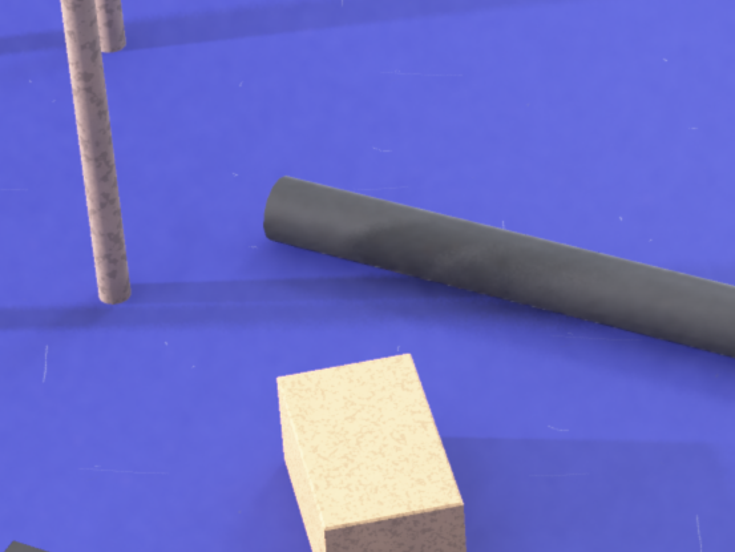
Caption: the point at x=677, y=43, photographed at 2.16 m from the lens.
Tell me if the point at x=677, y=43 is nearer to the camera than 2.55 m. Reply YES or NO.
YES.
